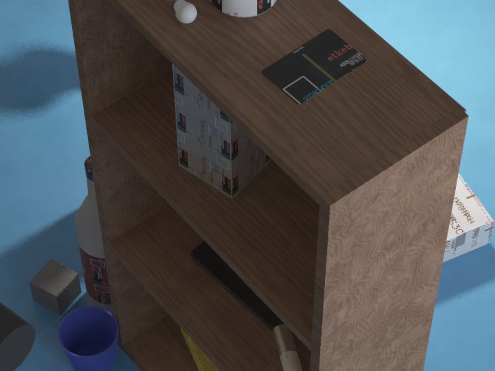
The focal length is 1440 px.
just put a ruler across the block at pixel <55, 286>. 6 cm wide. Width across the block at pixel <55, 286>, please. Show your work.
Real size ≈ 6.0 cm (as stated)
Answer: 6.0 cm
